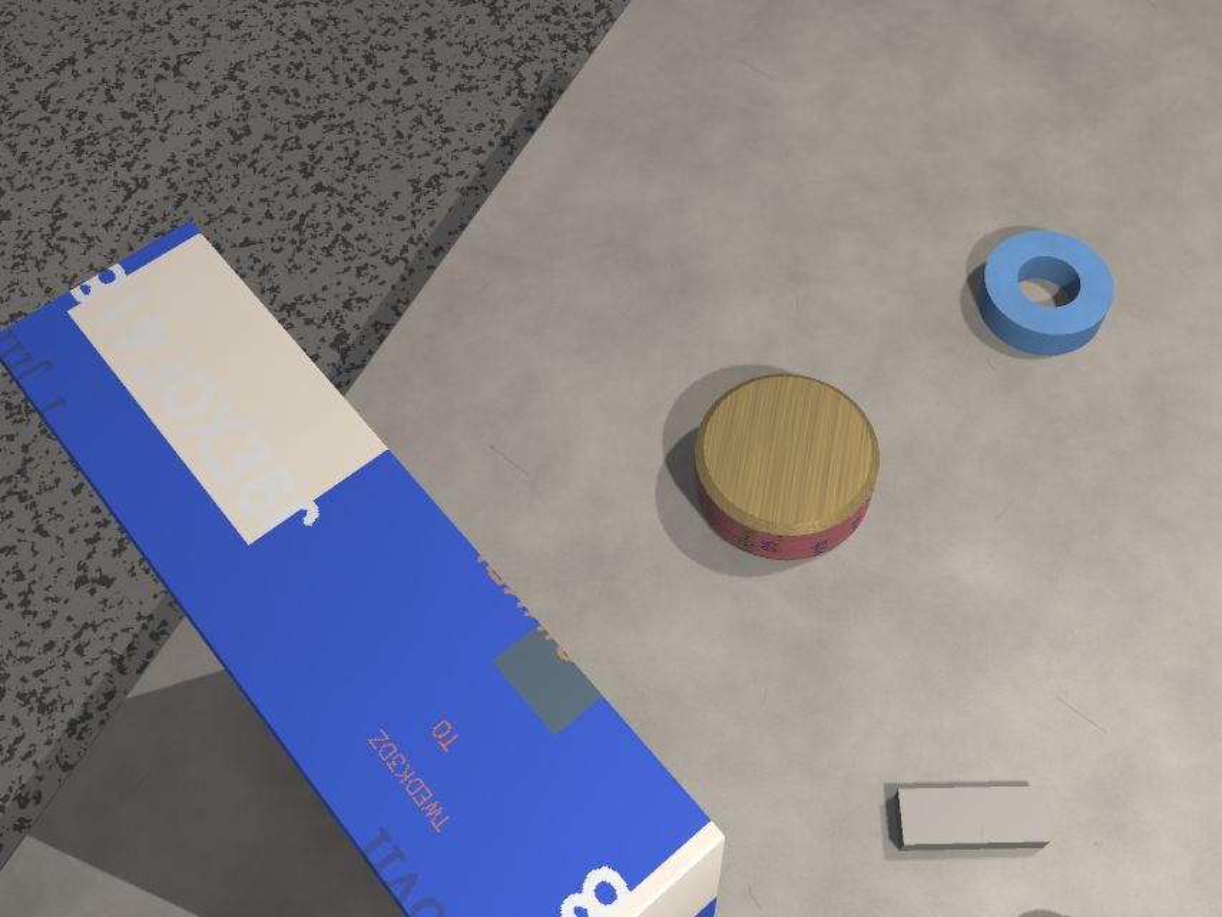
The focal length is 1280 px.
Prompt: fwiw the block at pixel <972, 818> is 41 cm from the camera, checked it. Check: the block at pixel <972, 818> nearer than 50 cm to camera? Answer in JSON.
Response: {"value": true}

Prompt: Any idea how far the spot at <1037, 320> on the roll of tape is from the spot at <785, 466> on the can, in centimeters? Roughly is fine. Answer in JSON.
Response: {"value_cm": 12}

